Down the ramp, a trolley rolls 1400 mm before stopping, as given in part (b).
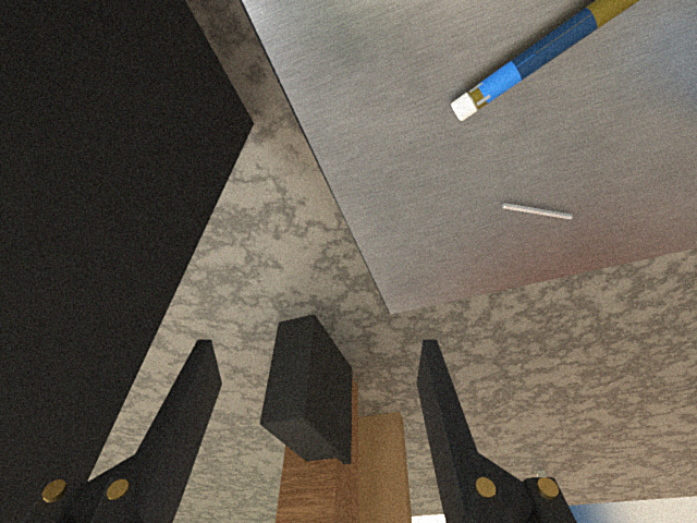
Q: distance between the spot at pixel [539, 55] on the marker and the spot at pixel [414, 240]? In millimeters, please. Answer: 151
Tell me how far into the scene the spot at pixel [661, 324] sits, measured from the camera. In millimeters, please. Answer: 1579
